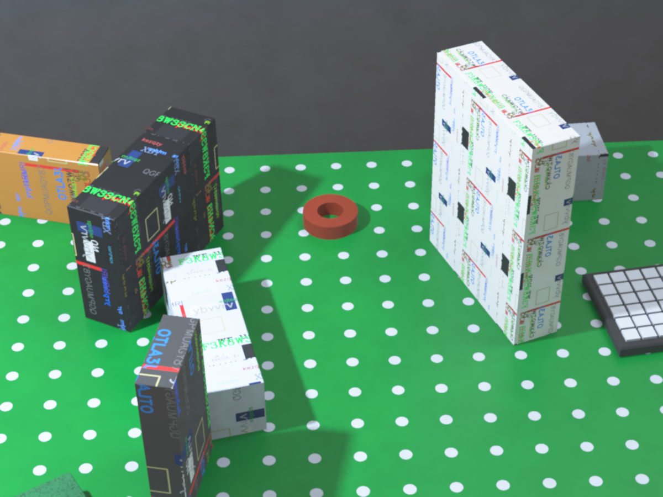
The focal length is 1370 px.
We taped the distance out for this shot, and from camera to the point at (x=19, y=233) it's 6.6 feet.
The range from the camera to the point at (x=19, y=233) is 6.6 feet.
